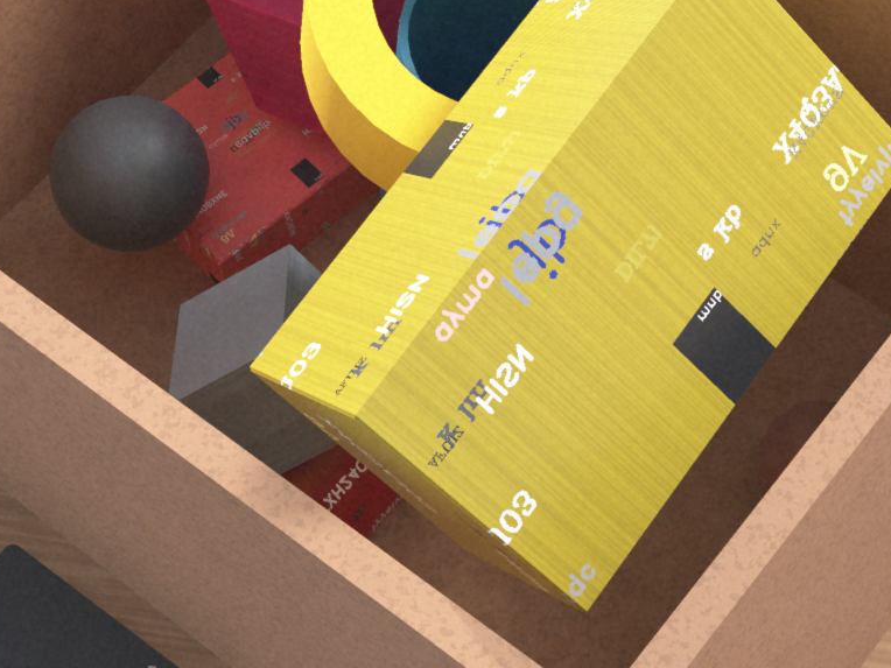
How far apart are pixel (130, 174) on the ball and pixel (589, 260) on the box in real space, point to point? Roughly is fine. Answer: 0.27 metres
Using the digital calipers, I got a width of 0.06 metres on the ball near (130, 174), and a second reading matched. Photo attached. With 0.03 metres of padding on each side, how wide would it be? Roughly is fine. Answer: 0.12 metres
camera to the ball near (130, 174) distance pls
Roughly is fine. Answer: 0.85 metres
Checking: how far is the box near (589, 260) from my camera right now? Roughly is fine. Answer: 0.63 metres
